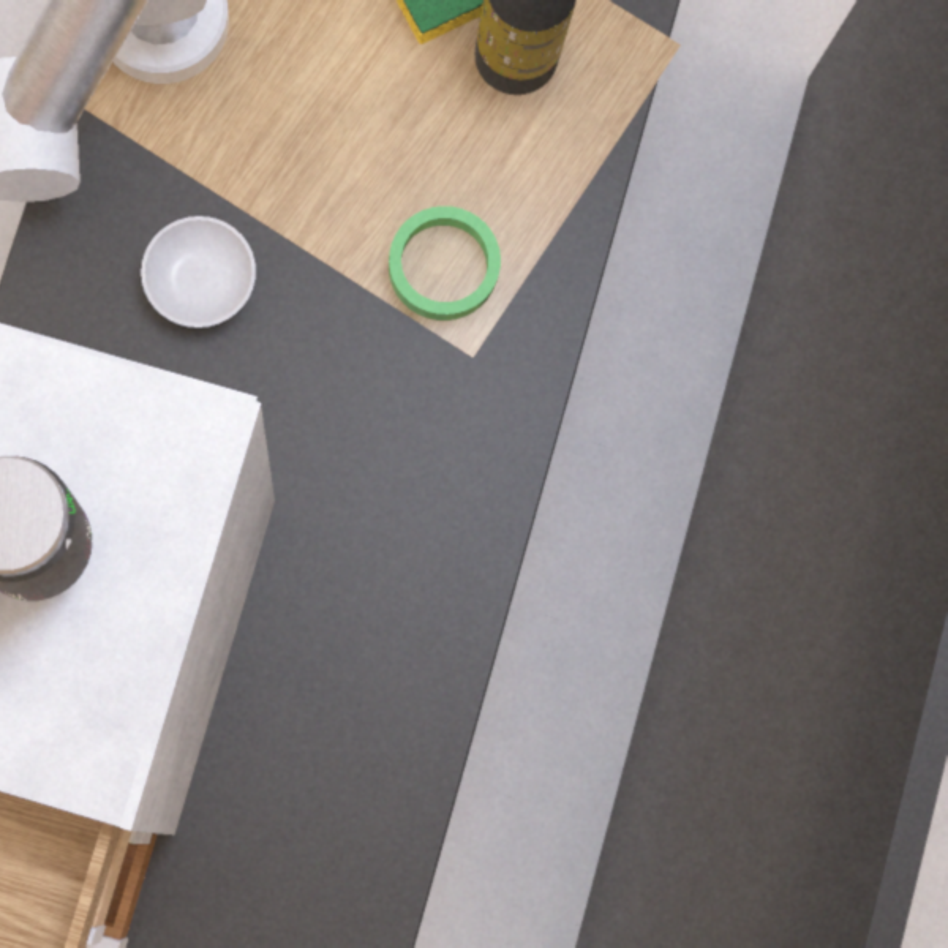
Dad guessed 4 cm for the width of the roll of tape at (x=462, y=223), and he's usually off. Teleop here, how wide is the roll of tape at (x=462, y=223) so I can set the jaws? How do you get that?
Depth ≈ 185.4 cm
Edges: (389, 263), (500, 263)
Size in pixels = 500 - 389 = 111 px
Focal length ≈ 2130 px
True size = depth × size in pixels / focal length = 185.4 × 111 / 2130 = 9.7 cm
